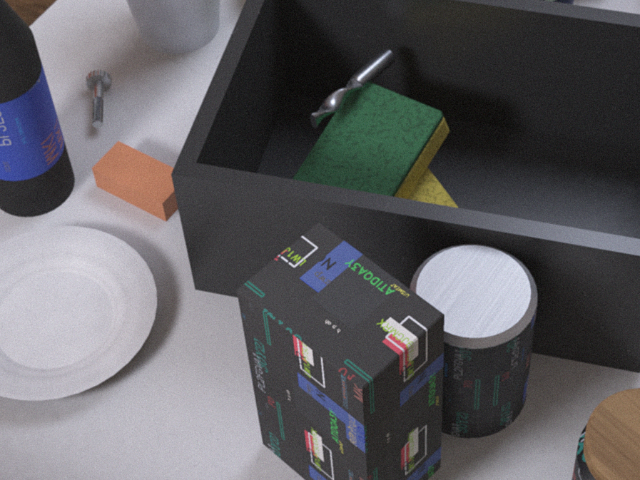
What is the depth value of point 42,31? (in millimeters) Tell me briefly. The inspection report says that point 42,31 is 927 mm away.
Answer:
That's 927 millimeters.
